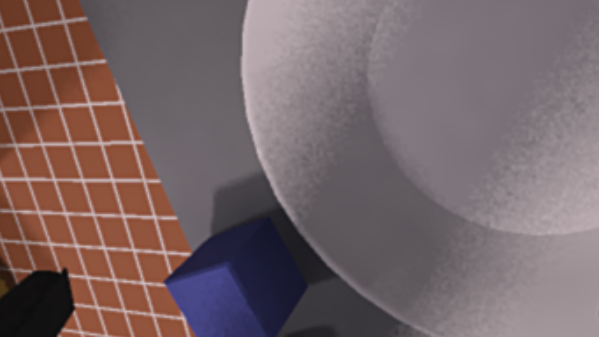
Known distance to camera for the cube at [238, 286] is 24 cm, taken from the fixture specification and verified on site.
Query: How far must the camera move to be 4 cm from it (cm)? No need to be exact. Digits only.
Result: 20
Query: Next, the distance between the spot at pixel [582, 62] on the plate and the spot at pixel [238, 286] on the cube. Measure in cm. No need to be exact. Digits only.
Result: 16
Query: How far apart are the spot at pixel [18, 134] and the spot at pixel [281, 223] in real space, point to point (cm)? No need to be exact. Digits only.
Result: 17
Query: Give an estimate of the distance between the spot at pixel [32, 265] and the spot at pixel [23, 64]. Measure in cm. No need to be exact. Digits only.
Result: 14
